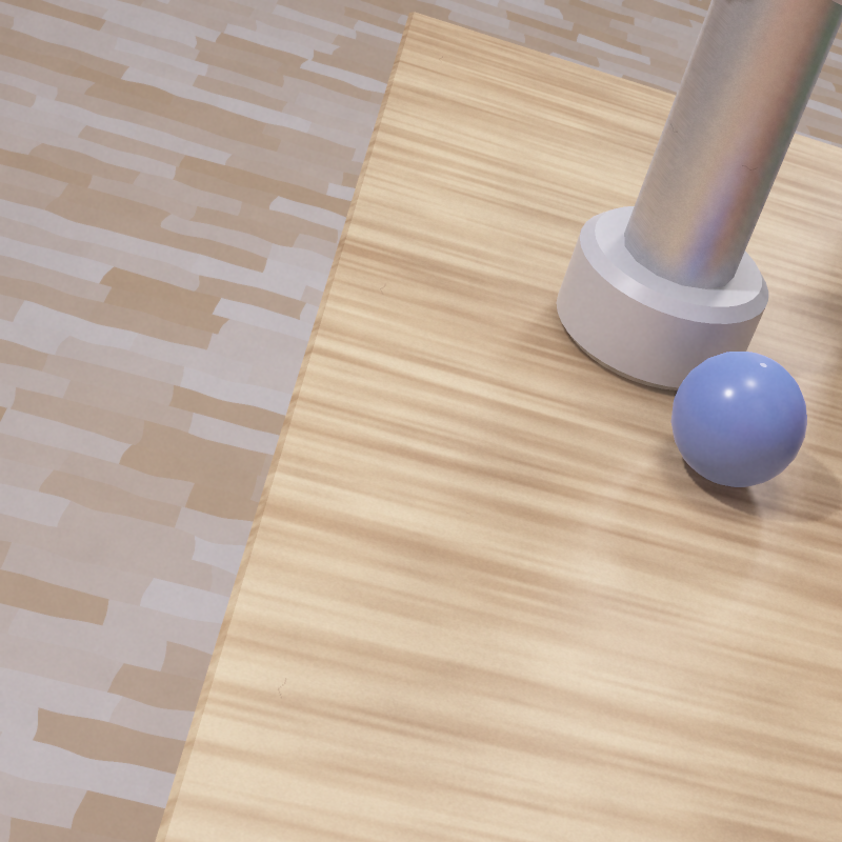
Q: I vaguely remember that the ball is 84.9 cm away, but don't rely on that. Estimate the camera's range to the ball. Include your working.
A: Physical span ≈ 4.2 cm
Opposite edges: (672, 419), (806, 419)
Span in pixels = 806 − 672 = 134 px
Focal length ≈ 1750 px
Distance from the camera = focal length × physical span ÷ span in pixels = 1750 × 4.2 ÷ 134 = 54.9 cm
